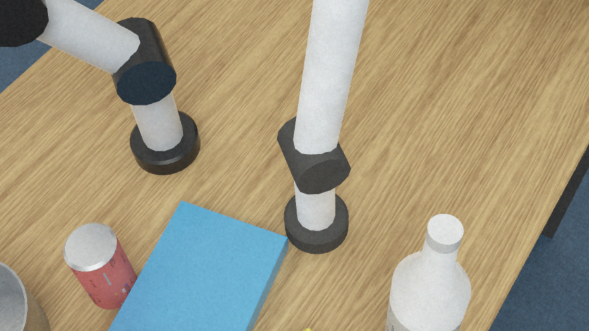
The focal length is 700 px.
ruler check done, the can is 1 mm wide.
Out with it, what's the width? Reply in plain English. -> 1 mm can't be right. It looks like about 64 mm.
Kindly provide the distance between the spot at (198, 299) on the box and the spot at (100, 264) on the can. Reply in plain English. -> I get 136 mm.
